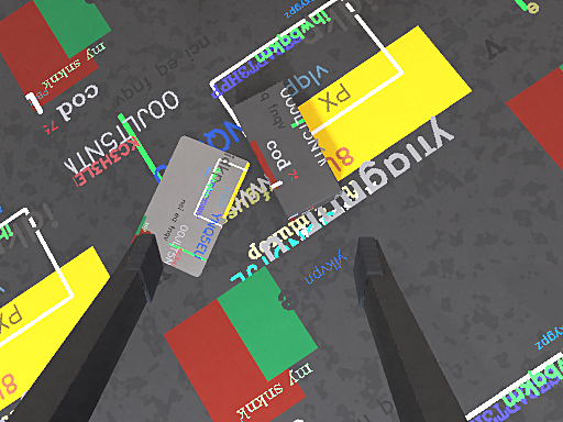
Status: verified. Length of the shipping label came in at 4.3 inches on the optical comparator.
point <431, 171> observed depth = 10 inches
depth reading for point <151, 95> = 11 inches
